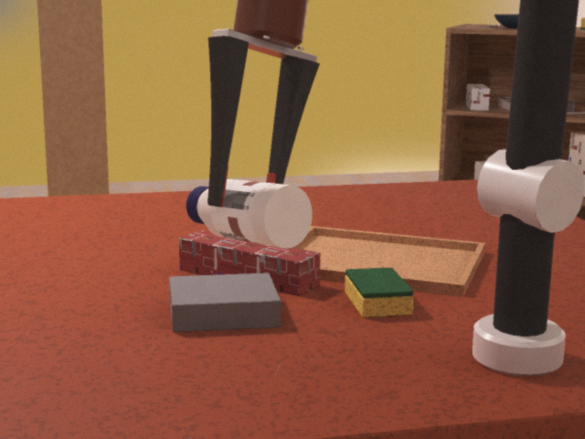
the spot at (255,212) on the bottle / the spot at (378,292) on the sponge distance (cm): 40.7
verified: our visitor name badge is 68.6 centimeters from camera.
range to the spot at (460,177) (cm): 329.5
